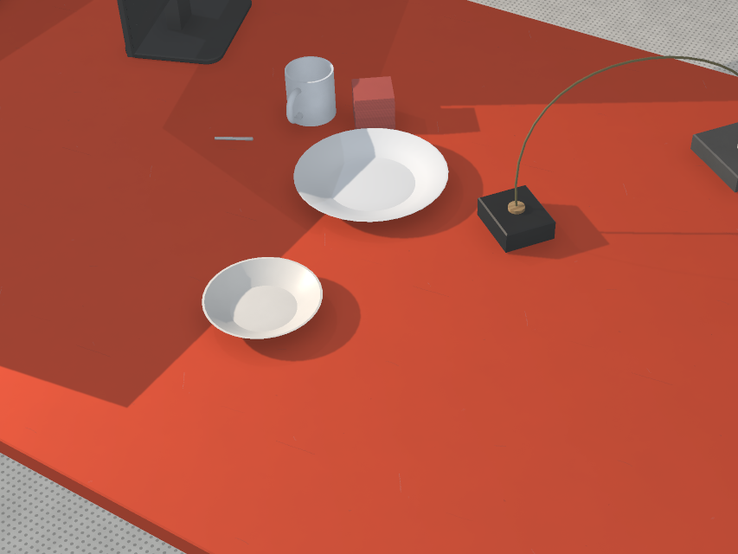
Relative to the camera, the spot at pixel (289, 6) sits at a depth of 2.2 m.
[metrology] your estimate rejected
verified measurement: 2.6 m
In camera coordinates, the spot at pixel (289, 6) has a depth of 2.6 m.
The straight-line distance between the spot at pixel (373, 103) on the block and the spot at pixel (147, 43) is 0.5 m.
